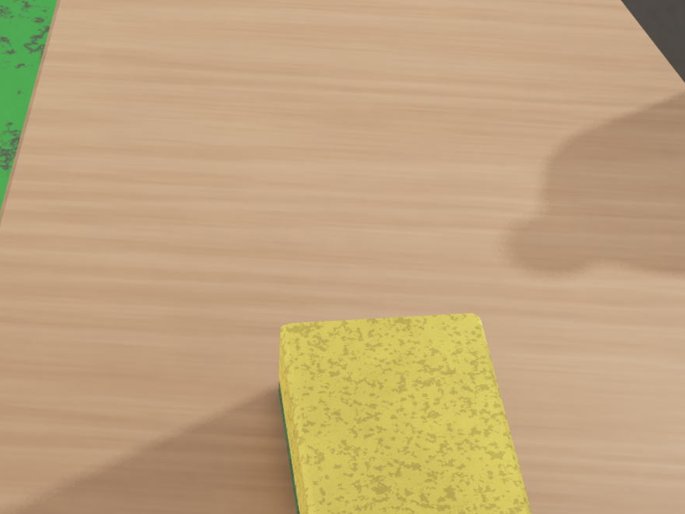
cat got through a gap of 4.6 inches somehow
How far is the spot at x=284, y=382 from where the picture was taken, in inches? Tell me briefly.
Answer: Relative to the camera, the spot at x=284, y=382 sits at a depth of 29.8 inches.
